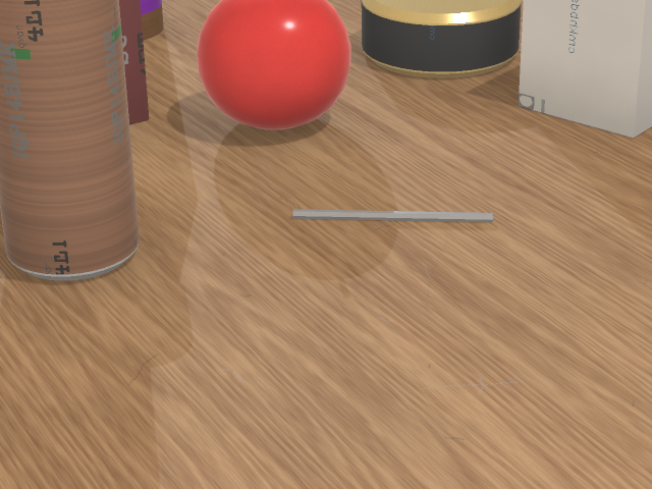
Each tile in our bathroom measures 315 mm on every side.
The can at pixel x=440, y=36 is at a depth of 740 mm.
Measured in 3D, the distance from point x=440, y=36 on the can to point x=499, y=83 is 39 mm.
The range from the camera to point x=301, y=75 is 659 mm.
